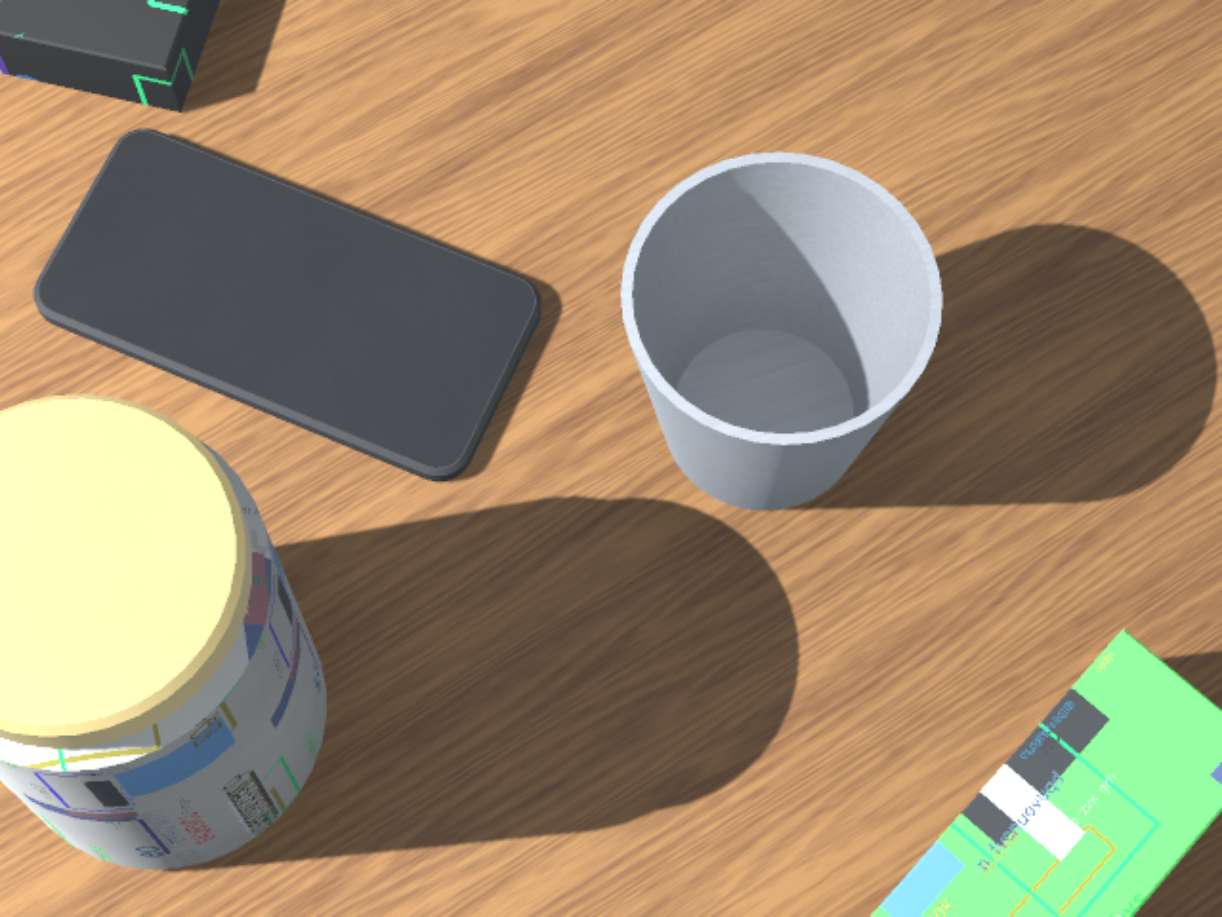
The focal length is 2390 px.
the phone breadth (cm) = 7
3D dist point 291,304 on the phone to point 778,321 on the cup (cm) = 15
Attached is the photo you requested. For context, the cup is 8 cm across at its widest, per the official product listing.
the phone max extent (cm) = 14
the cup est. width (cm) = 8
